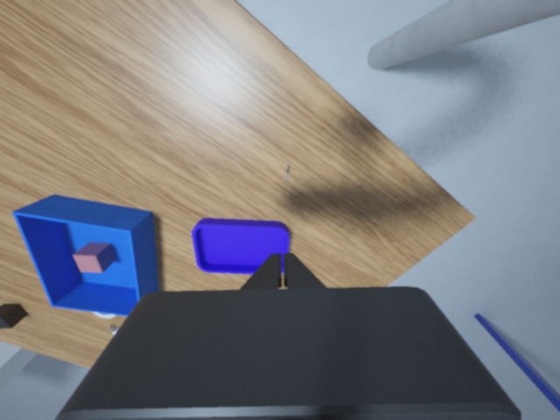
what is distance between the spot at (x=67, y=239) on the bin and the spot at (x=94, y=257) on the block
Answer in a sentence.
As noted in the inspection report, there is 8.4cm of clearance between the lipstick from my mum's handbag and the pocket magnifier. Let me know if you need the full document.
The vector from the spot at (x=67, y=239) on the bin to the spot at (x=94, y=257) on the block has a length of 8.2cm.
